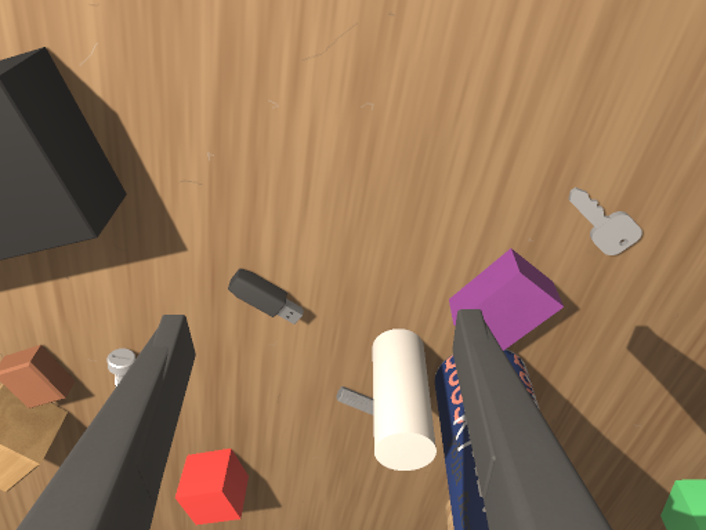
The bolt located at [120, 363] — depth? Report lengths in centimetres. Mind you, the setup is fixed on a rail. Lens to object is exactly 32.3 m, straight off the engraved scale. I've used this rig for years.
32.3 m can't be right. It looks like about 32.3 centimetres.
